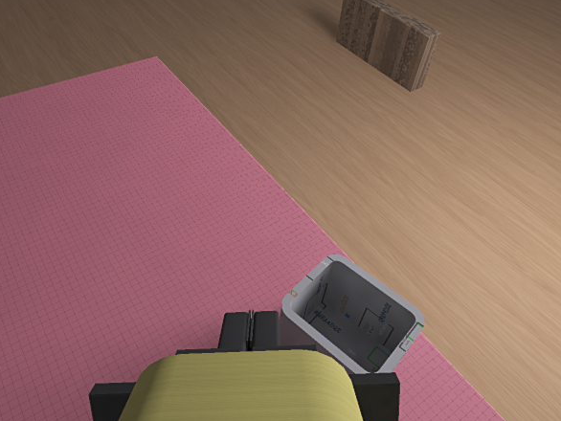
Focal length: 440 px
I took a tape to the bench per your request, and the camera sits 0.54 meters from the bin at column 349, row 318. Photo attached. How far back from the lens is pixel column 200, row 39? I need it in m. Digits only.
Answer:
2.98
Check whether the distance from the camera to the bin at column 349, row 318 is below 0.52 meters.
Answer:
No
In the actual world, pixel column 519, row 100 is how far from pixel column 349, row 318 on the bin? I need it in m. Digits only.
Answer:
2.74
